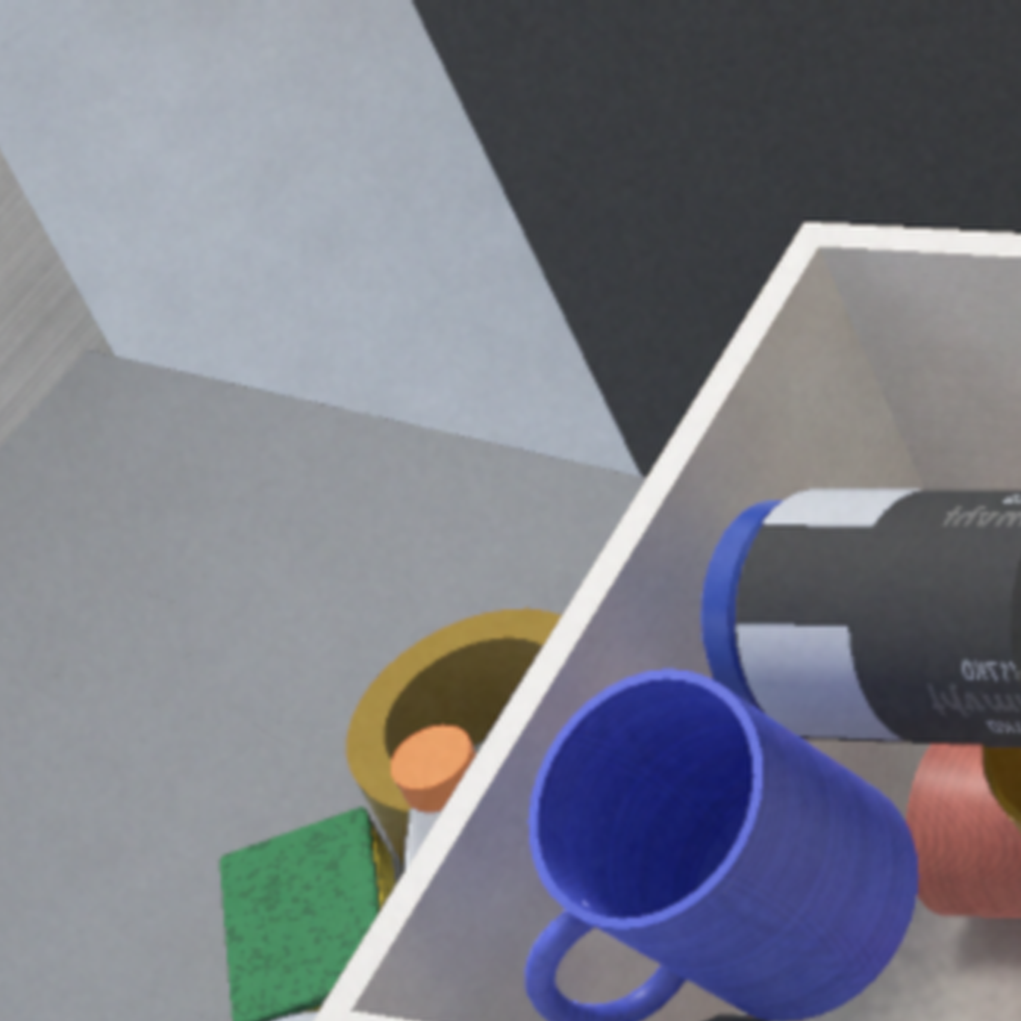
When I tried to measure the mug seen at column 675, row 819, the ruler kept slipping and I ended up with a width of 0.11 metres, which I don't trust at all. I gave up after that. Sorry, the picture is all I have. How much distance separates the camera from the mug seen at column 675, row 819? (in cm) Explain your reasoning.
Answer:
Real span ≈ 12.7 cm
Edge pixels: (534, 853), (916, 853)
Apparent span = 916 - 534 = 382 px
Focal length ≈ 5280 px
Depth = focal length × real span / apparent span = 5280 × 12.7 / 382 = 175.5 cm
